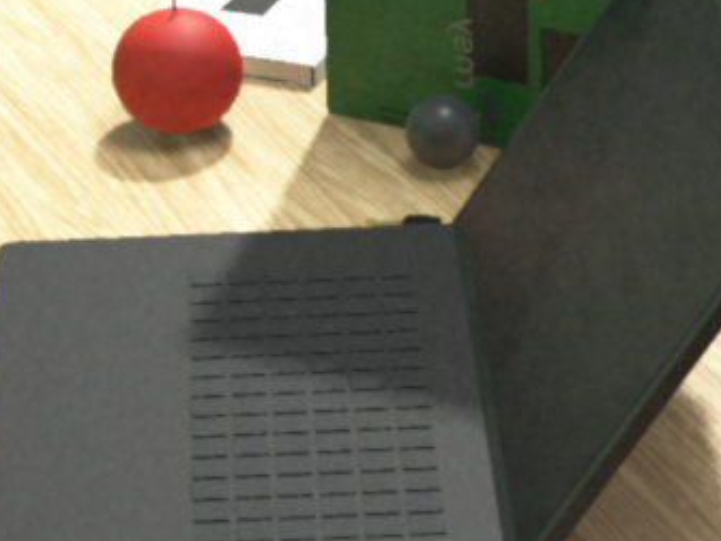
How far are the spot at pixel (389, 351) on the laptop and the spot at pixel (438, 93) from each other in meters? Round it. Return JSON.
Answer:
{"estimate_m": 0.3}
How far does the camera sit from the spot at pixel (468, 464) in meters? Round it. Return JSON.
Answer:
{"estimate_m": 1.7}
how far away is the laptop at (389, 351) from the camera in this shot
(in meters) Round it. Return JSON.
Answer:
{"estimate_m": 1.8}
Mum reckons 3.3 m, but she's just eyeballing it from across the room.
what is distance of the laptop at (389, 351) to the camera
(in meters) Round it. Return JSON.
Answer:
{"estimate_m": 1.8}
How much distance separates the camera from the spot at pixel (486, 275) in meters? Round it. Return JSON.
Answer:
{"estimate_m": 1.8}
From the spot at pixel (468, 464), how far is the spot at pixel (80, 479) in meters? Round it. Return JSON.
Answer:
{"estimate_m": 0.2}
